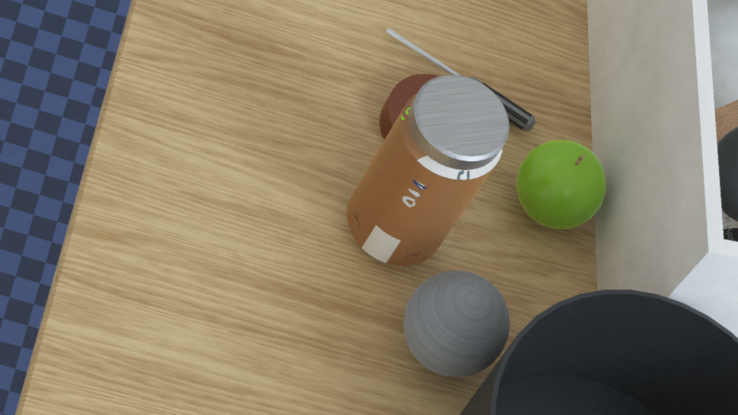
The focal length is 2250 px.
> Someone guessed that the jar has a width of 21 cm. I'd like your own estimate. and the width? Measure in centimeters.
Approx. 6 centimeters.
